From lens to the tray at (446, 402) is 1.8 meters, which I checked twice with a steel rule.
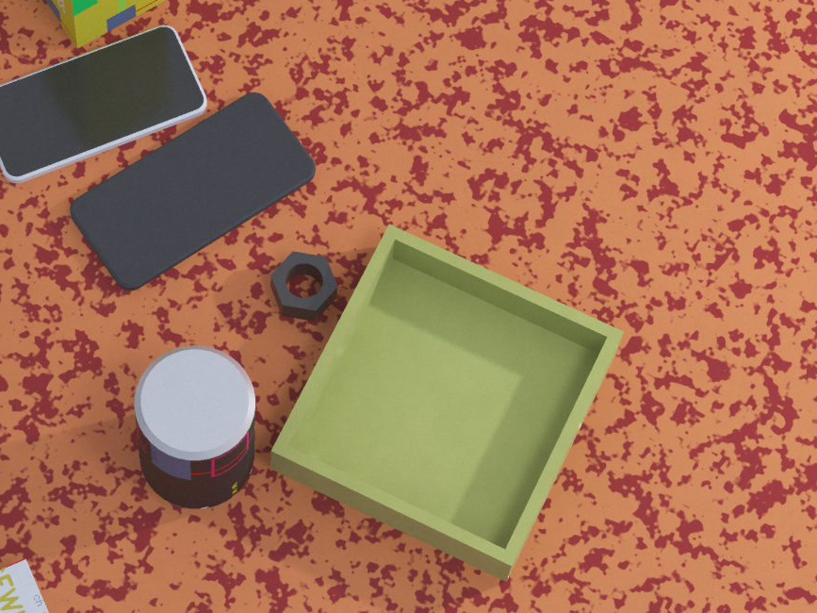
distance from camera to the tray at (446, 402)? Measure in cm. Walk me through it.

Distance ≈ 180.0 cm (given)
So the depth is 180.0 cm.
